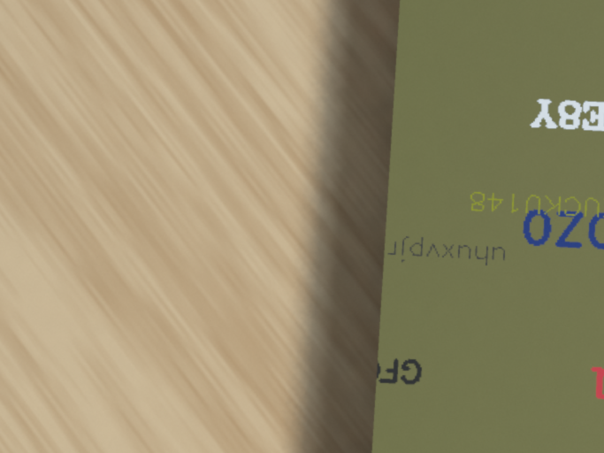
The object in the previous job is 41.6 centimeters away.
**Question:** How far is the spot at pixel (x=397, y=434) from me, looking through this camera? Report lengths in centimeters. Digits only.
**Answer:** 74.6

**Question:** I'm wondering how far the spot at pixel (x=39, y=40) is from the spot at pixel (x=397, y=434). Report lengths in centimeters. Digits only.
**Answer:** 11

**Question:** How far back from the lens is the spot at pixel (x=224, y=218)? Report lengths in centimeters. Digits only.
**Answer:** 77.5

